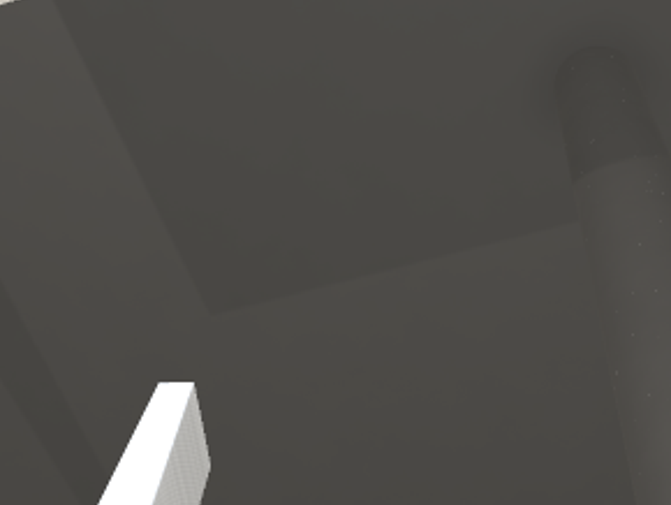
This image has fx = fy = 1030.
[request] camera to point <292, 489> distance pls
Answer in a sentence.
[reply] It's about 140.3 cm away.
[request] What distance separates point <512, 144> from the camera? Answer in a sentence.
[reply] It's roughly 112.2 cm from the lens.
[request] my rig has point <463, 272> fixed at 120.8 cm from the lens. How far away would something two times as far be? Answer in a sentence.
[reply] Going by the figure you gave, it's 241.6 cm.
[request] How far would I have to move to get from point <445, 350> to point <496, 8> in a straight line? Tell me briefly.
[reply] 43.1 cm
